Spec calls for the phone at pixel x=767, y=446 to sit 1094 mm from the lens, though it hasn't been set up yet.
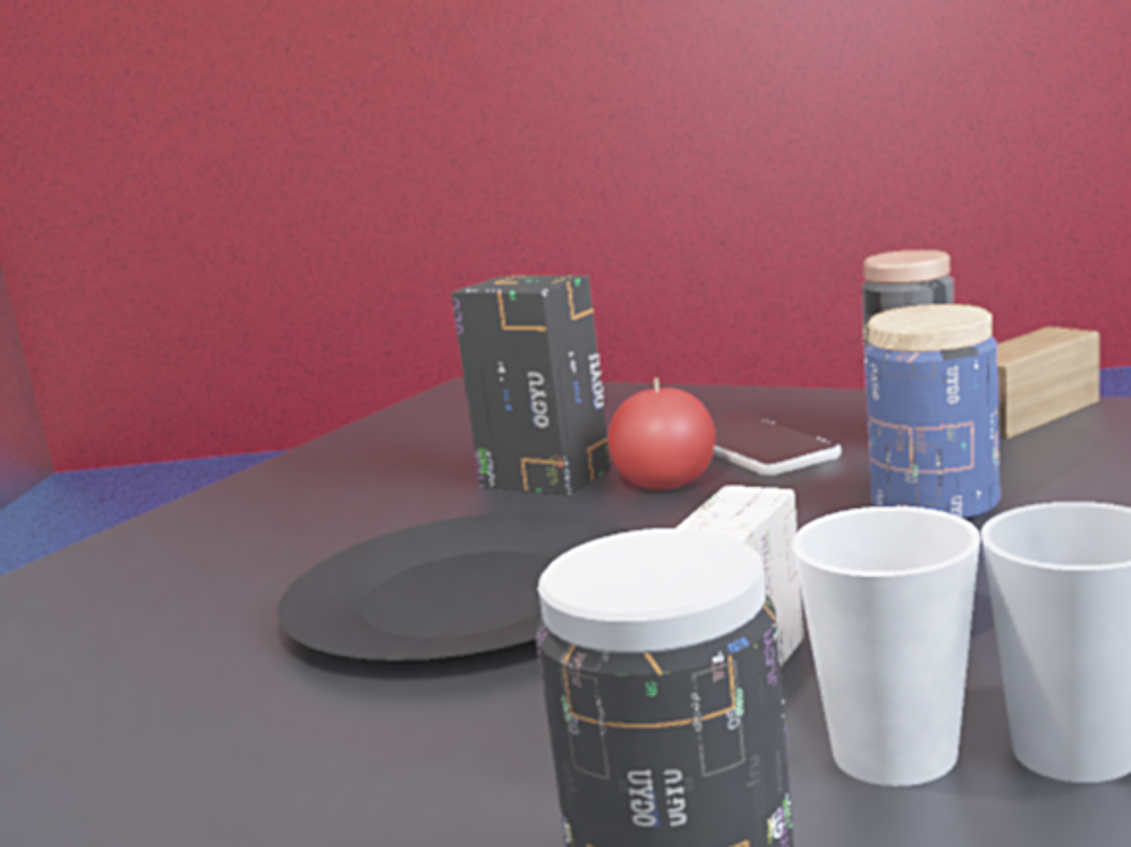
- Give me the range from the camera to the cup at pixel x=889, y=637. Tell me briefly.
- Roughly 540 mm from the viewpoint.
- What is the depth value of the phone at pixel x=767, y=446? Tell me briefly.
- Close to 1048 mm.
